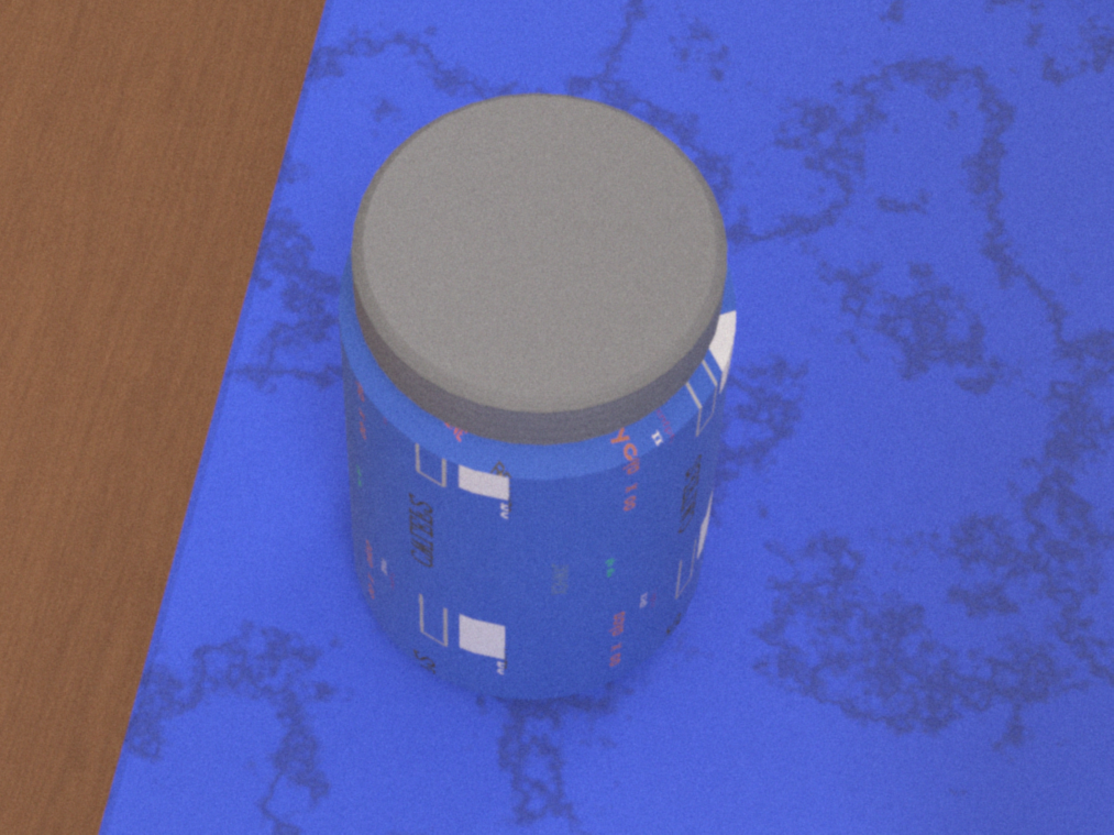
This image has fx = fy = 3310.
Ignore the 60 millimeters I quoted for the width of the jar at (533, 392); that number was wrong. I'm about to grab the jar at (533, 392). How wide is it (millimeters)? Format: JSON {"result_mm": 65}
